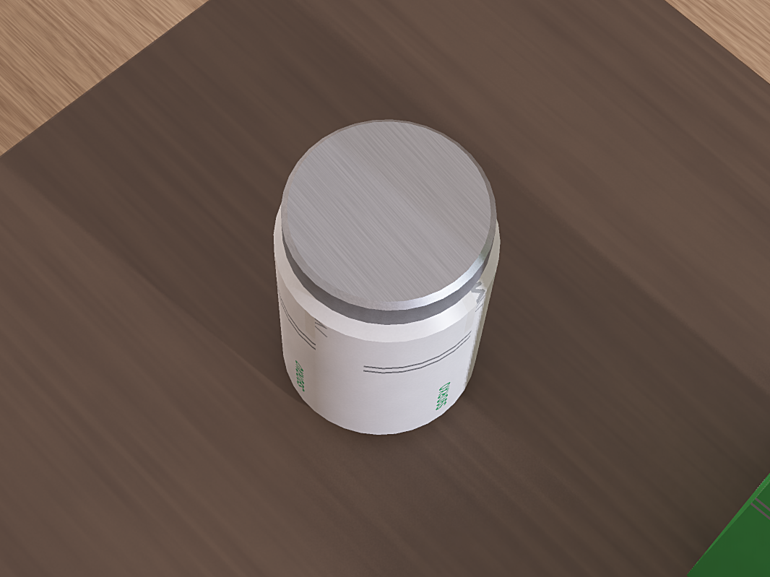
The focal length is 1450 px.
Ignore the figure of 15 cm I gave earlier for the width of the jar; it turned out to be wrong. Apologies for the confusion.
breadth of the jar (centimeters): 7.1
